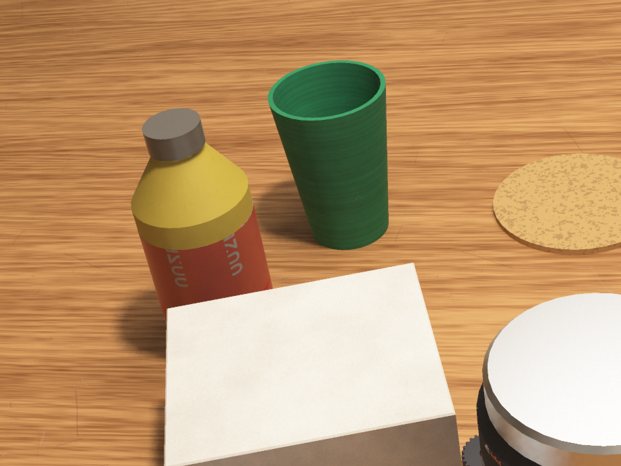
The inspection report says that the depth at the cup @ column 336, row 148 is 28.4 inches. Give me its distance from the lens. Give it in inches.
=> 28.4 inches.
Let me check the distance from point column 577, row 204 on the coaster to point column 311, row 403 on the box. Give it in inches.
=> Around 11.7 inches.
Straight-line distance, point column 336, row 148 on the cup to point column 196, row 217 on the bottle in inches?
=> Around 4.8 inches.
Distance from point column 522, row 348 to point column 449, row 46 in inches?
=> Around 22.7 inches.
